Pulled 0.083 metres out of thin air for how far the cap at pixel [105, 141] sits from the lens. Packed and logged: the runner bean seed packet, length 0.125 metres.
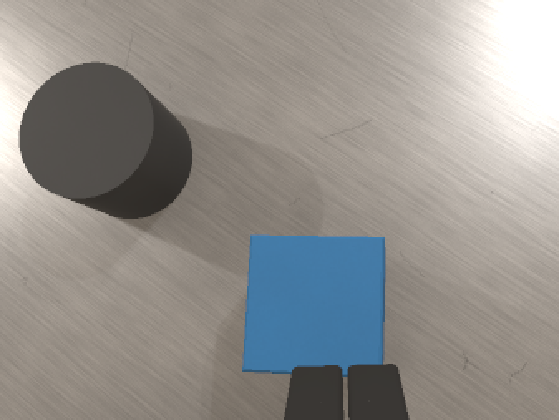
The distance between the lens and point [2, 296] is 0.184 metres.
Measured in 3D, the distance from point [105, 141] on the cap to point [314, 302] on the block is 0.078 metres.
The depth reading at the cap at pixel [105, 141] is 0.154 metres.
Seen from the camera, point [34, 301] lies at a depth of 0.181 metres.
